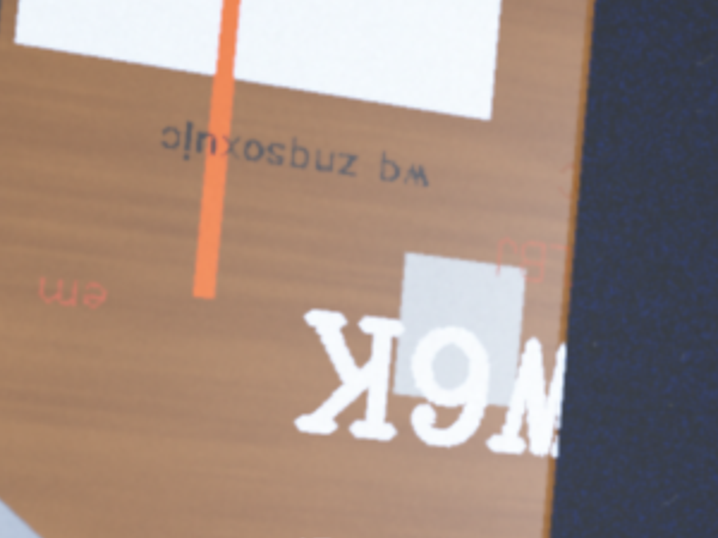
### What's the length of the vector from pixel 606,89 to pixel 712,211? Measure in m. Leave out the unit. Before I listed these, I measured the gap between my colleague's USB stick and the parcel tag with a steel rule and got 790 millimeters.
0.09

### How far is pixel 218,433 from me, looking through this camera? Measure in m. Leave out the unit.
0.183

